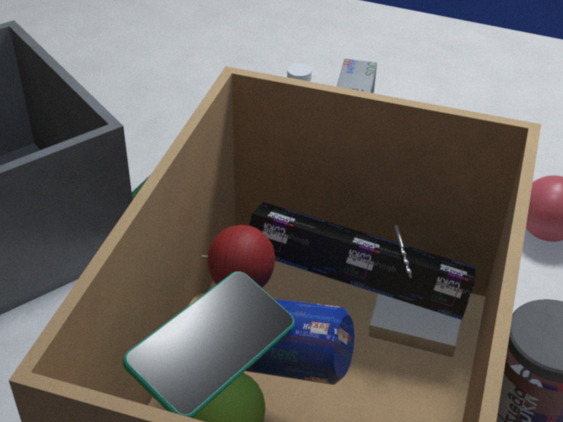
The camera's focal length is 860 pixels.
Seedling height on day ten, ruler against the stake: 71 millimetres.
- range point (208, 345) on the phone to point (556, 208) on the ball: 455 millimetres
